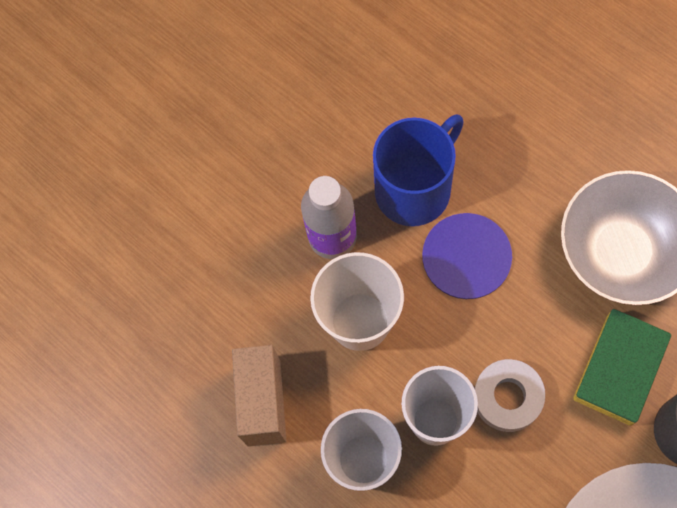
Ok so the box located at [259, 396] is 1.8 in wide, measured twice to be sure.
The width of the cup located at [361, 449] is 3 in.
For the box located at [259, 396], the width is 1.8 in.
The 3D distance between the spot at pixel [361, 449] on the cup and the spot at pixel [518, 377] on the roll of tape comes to 7 in.
